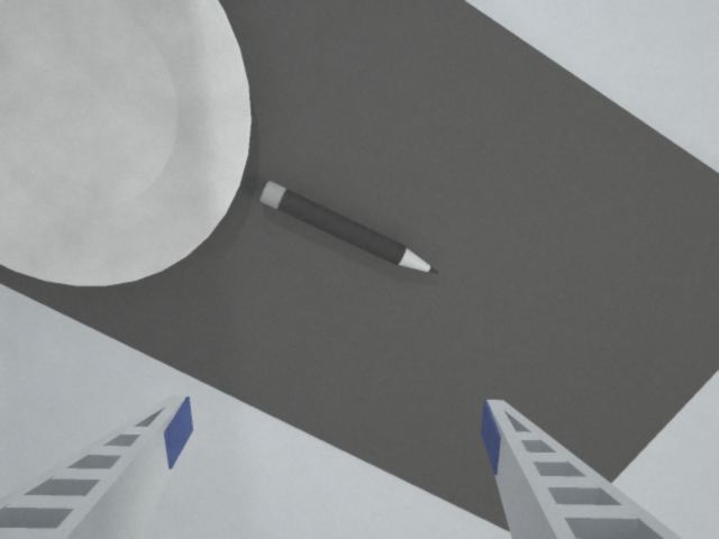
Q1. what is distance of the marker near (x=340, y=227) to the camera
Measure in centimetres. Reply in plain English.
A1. Estimated at 34.3 cm.

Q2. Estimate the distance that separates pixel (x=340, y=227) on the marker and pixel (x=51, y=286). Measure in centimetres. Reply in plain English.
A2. Close to 22.4 cm.

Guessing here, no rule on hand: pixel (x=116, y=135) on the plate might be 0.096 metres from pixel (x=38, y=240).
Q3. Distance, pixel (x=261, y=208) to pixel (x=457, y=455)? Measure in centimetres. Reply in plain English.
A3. About 25.9 cm, straight-line.

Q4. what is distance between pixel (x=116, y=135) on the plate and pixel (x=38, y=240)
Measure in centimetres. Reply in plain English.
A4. approx 9.4 cm

